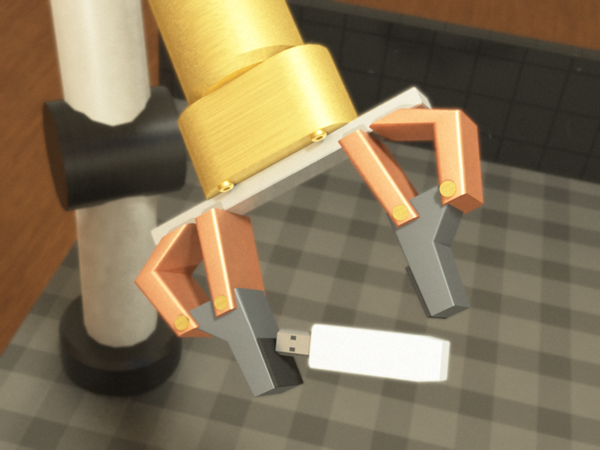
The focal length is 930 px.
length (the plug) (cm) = 5.3
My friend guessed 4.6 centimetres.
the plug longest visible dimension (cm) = 5.3
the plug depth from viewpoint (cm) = 27.1
